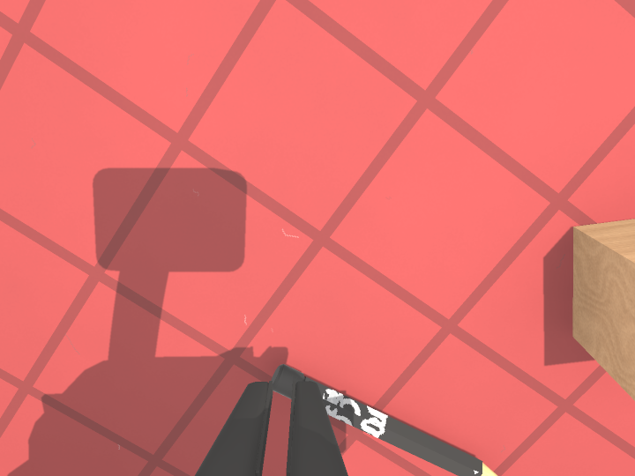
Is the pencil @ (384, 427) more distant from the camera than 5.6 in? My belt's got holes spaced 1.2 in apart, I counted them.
yes
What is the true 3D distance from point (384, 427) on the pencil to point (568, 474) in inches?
3.1
